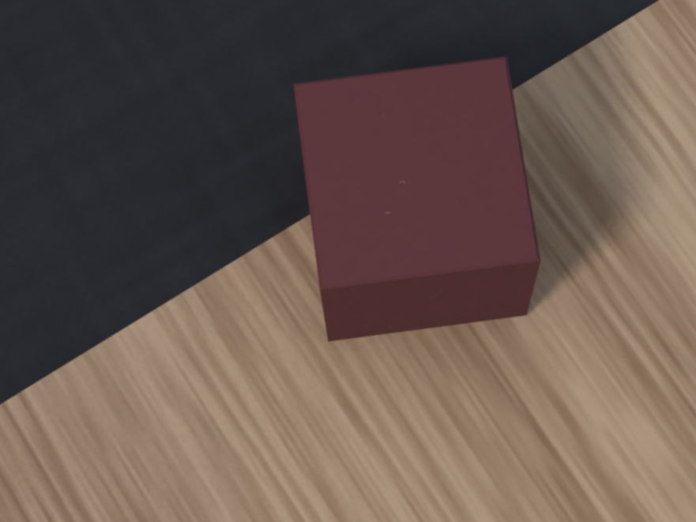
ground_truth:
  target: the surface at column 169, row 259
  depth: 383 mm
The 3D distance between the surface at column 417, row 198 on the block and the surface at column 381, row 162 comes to 10 mm.
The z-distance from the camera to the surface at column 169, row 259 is 383 mm.
